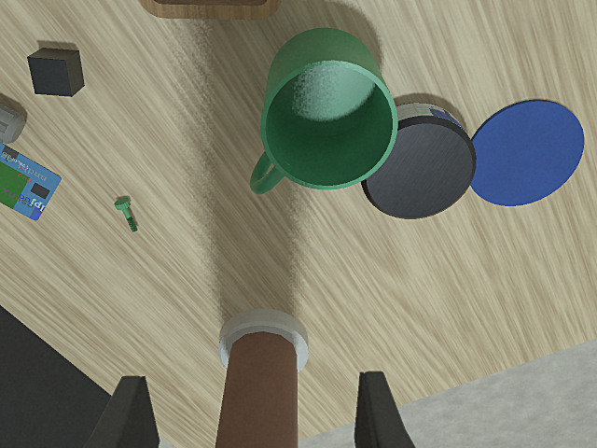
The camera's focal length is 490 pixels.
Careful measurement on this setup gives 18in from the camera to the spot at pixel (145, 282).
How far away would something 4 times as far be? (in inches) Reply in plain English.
That would be 72in.
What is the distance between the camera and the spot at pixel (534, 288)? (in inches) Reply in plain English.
18.2in.
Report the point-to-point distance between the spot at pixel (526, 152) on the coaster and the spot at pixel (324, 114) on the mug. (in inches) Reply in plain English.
Straight line: 6.3in.
